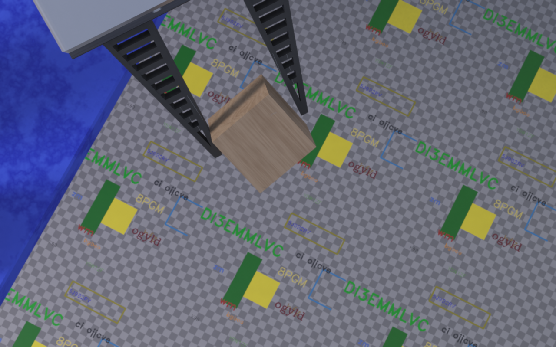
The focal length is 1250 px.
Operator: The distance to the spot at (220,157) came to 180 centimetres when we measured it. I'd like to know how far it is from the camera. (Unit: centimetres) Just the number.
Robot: 180
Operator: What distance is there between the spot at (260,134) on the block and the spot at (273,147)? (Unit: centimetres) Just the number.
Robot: 1.1
